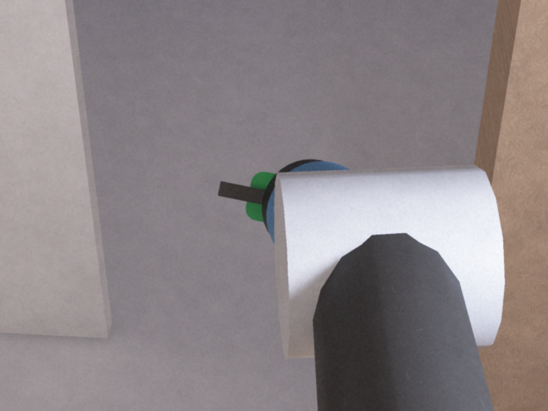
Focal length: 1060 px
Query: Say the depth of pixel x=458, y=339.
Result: 416 millimetres
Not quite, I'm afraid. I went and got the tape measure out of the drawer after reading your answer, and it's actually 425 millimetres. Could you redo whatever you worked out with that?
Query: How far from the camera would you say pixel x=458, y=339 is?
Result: 425 millimetres
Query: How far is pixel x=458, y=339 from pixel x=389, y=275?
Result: 44 millimetres
